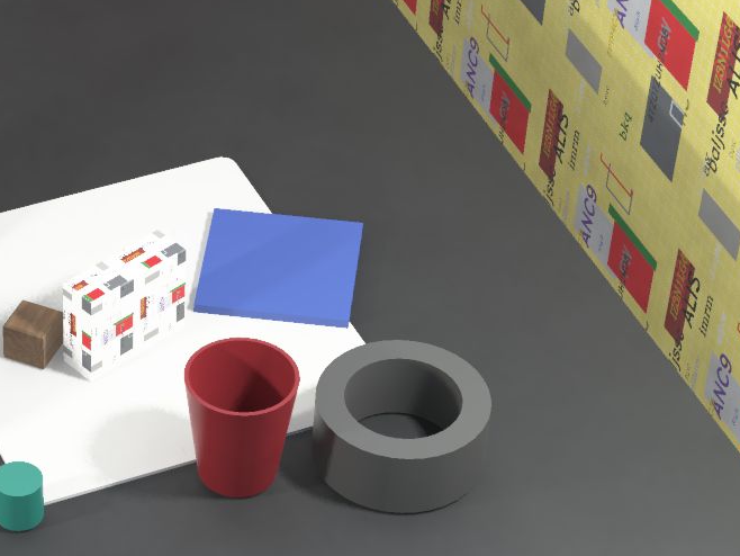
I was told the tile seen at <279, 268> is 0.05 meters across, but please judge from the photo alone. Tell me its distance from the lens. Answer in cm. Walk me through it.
Real size: about 10.6 cm
Edges: (204, 259), (355, 275)
Apparent size = sqrt((355 - 204)^2 + (275 - 259)^2) = 152 px
Focal length: about 2730 px
Distance from the camera = focal length * real size / apparent size = 2730 * 10.6 / 152 = 190.4 cm
